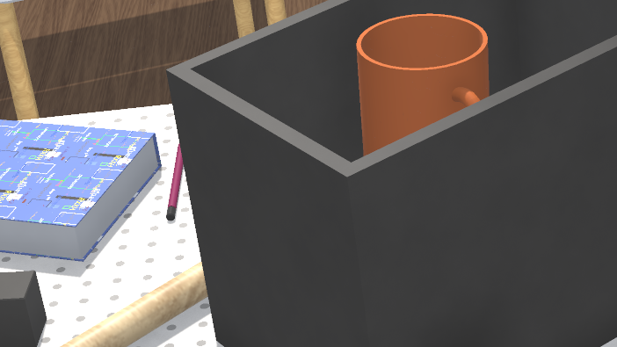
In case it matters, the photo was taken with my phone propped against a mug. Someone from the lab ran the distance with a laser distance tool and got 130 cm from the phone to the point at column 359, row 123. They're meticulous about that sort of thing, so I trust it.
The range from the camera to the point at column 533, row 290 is 118.7 cm.
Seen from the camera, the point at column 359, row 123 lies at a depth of 130 cm.
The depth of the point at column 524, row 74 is 137.4 cm.
